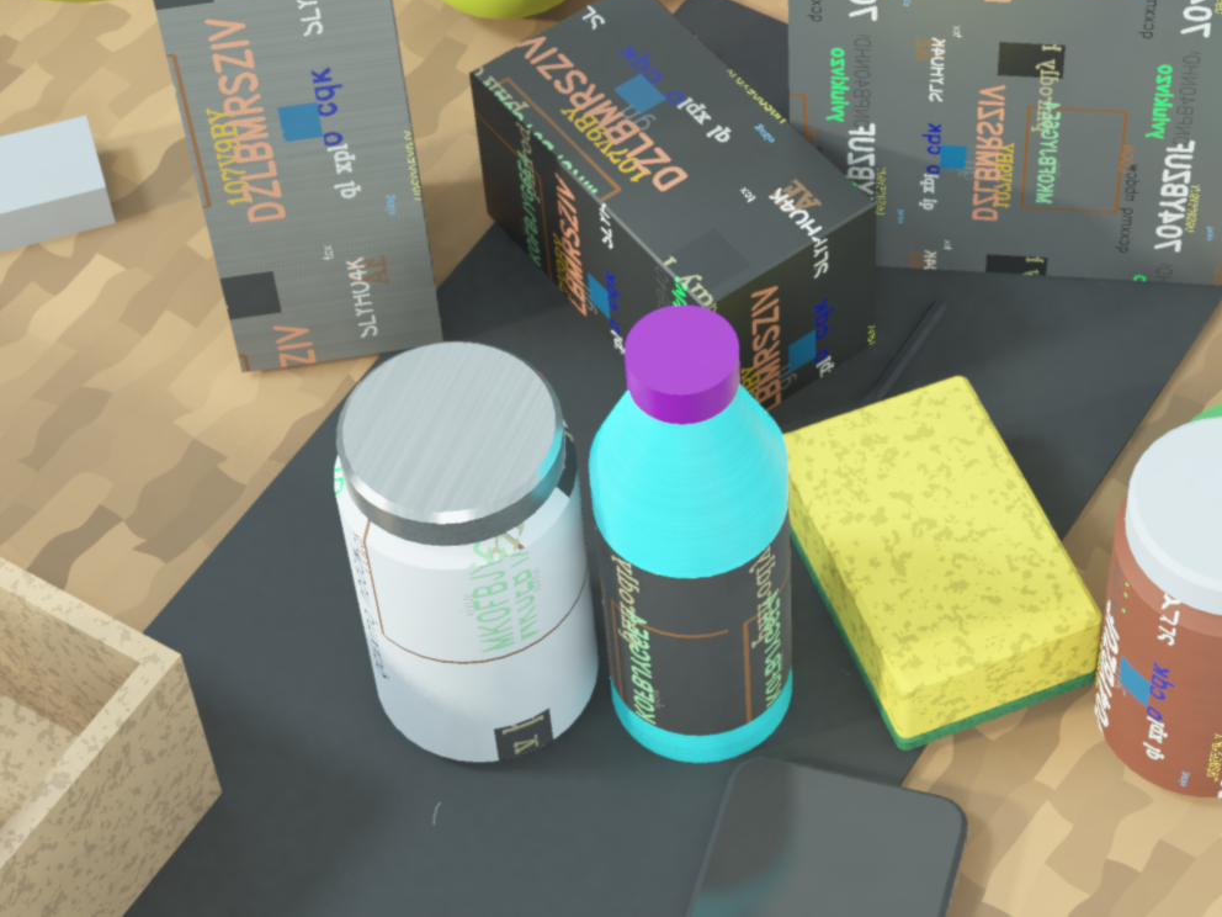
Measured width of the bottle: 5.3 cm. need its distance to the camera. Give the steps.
Real size ≈ 5.3 cm (your figure)
Edge pixels: (597, 542), (788, 525)
Size in pixels = √((788 − 597)² + (542 − 525)²) = 192 px
Focal length ≈ 3150 px
Distance from the camera = focal length × real size ÷ size in pixels = 3150 × 5.3 ÷ 192 = 87.0 cm
